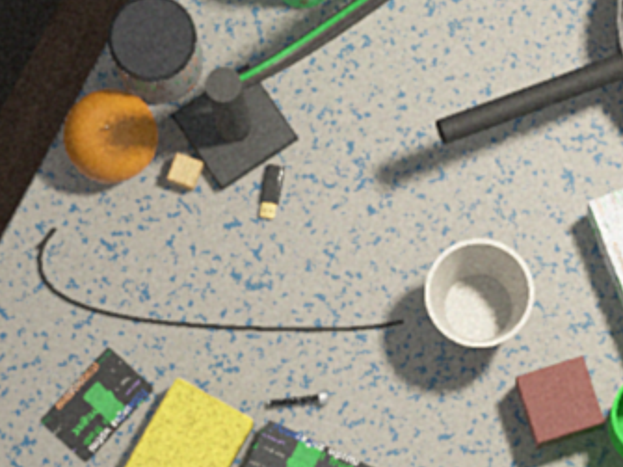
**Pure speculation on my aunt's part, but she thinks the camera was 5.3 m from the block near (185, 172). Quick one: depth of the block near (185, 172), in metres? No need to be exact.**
around 3.8 m

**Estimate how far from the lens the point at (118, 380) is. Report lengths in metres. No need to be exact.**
around 3.8 m

